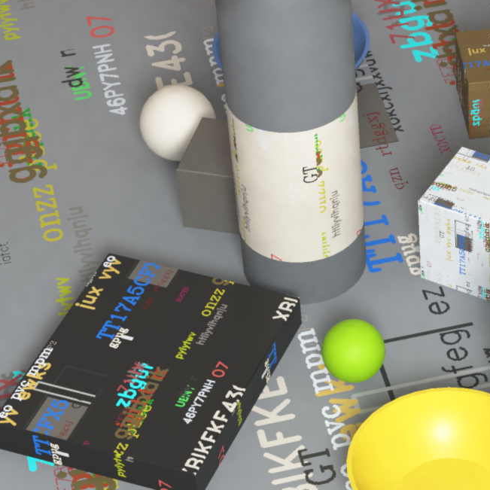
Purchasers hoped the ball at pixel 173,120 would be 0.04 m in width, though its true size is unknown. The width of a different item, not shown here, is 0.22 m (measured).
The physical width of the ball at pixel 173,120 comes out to 0.06 m.
